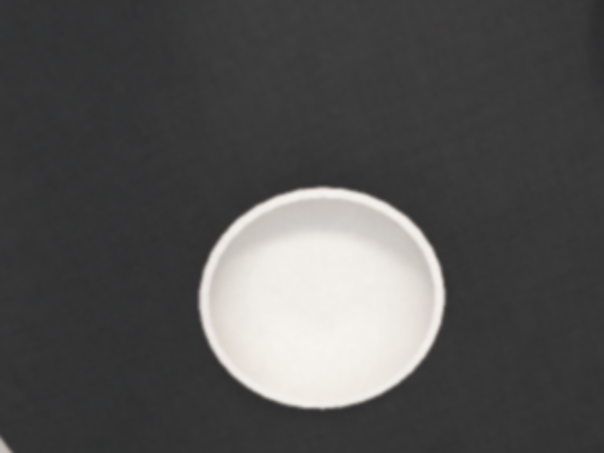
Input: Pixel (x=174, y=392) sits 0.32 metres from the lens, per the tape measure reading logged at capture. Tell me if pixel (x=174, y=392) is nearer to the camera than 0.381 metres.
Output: Yes
